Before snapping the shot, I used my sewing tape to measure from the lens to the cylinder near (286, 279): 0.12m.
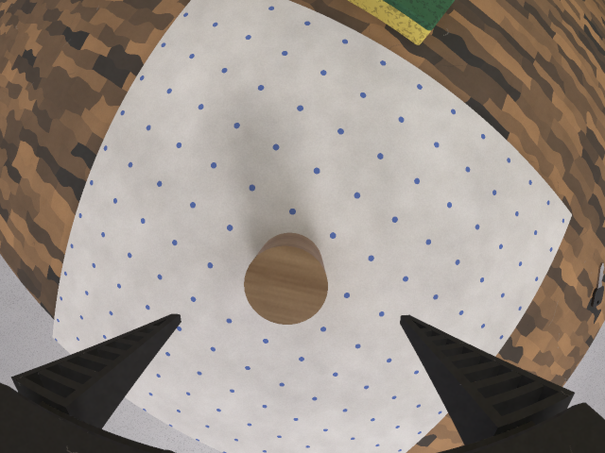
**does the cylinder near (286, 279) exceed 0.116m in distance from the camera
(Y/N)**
Y

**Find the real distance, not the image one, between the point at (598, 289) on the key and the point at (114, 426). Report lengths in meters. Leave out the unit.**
2.146

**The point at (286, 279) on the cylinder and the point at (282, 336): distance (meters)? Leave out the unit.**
0.063

